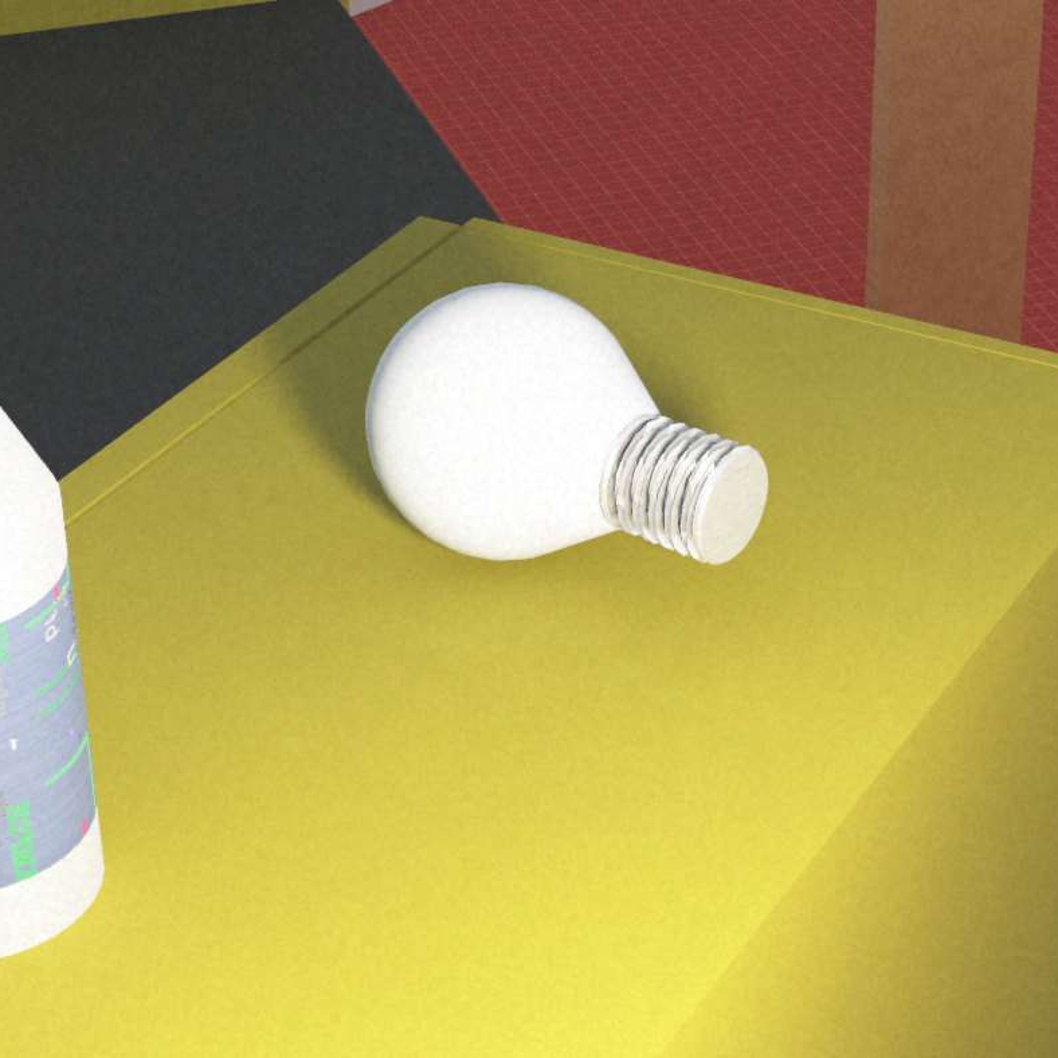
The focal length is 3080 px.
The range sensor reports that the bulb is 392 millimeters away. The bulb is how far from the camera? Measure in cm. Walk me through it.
Distance = 39.2 cm, as given
Answer: 39.2 cm
